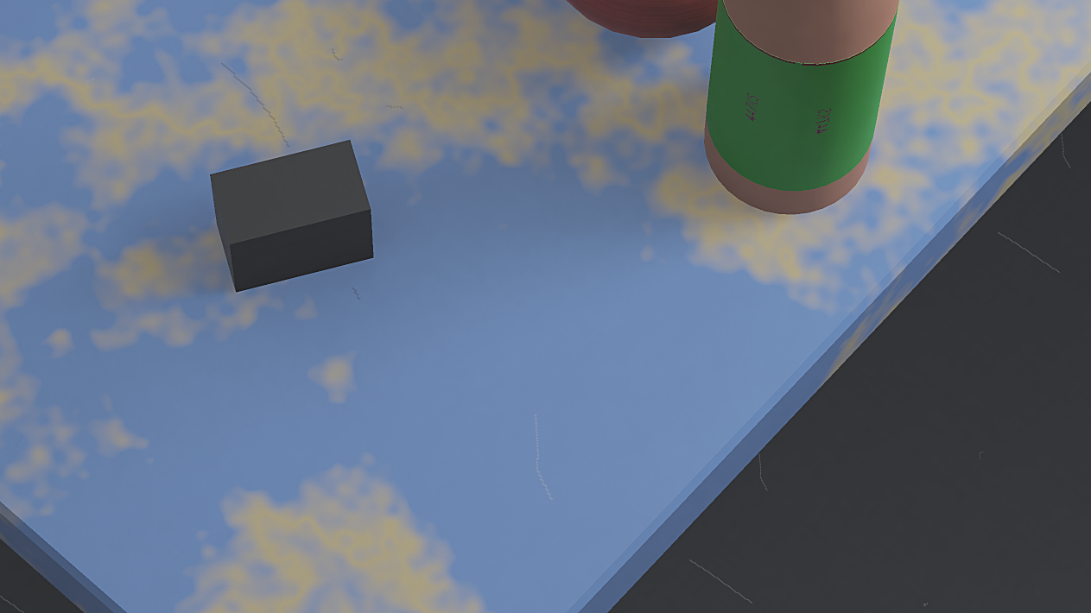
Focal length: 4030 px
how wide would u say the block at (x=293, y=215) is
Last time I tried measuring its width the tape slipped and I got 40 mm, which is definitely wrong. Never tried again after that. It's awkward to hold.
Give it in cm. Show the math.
Depth ≈ 109.3 cm
Opposite edges: (219, 234), (367, 197)
Apparent size = √((367 − 219)² + (234 − 197)²) = 153 px
True size = depth × apparent size / focal length = 109.3 × 153 / 4030 = 4.1 cm
